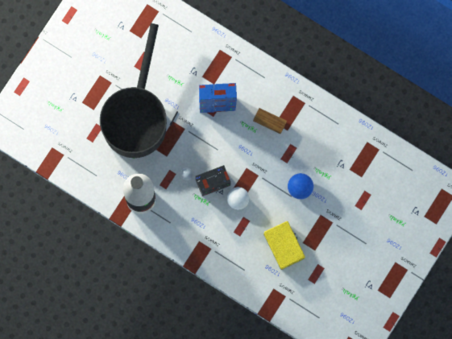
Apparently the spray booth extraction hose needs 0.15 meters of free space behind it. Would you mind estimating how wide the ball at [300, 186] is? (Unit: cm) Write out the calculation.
Depth ~ 428.6 cm
Edges: (288, 186), (313, 186)
Size in pixels = 313 - 288 = 25 px
Focal length ~ 1690 px
Real size = depth * size in pixels / focal length = 428.6 * 25 / 1690 = 6.3 cm
